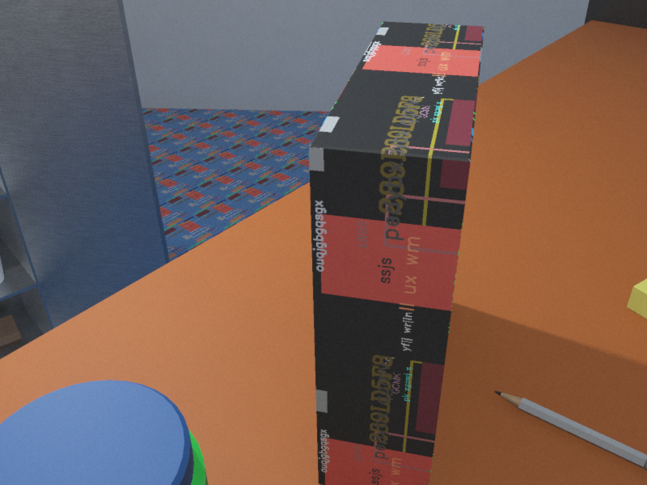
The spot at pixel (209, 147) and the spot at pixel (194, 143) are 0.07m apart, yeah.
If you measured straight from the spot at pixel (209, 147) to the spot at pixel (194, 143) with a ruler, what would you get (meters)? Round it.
0.07

